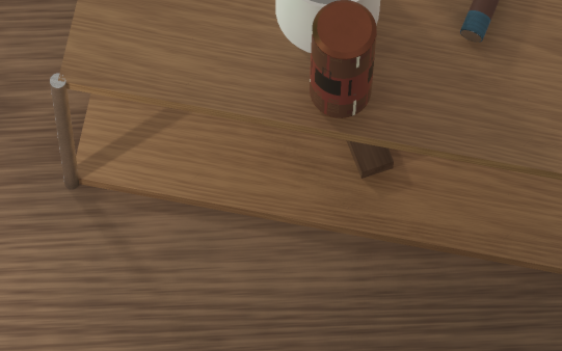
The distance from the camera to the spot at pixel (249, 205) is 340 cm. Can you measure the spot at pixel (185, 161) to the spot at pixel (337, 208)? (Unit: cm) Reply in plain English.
Measured point to point, the spot at pixel (185, 161) and the spot at pixel (337, 208) are 17 centimeters apart.
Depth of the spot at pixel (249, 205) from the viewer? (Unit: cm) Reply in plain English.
The spot at pixel (249, 205) has a depth from the camera of 340 centimeters.
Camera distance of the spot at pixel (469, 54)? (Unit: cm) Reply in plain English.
The spot at pixel (469, 54) has a depth from the camera of 319 centimeters.
